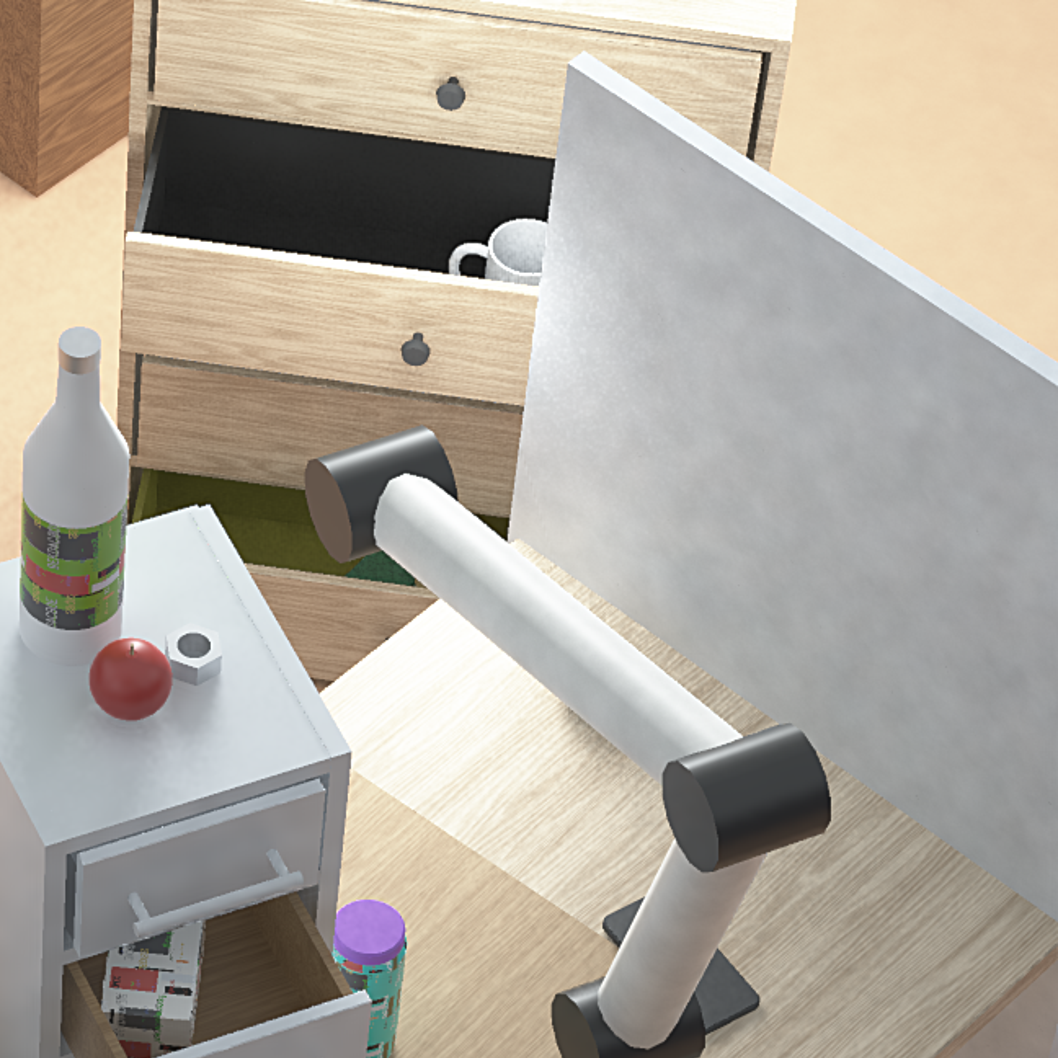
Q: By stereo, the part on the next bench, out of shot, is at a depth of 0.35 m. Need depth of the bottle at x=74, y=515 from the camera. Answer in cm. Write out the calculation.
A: Real size ≈ 7.4 cm
Edge pixels: (21, 495), (126, 497)
Apparent size = sqrt((126 - 21)^2 + (497 - 495)^2) = 105 px
Focal length ≈ 5340 px
Distance = focal length * real size / apparent size = 5340 * 7.4 / 105 = 376.3 cm
